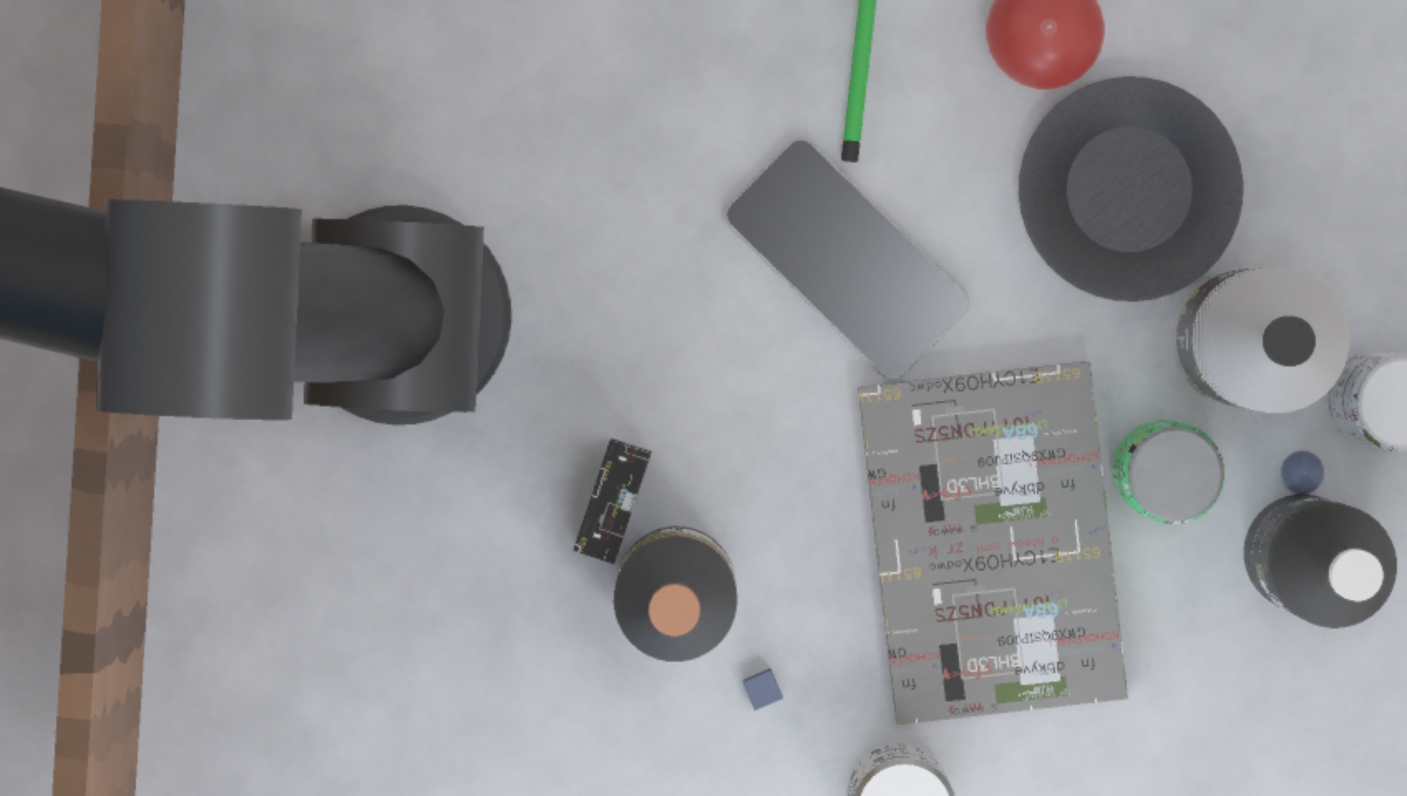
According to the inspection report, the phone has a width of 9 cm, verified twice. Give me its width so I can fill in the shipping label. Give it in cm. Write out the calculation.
Physical size = 9.0 cm (from the question)
There's nothing to calculate: the width is 9.0 cm.
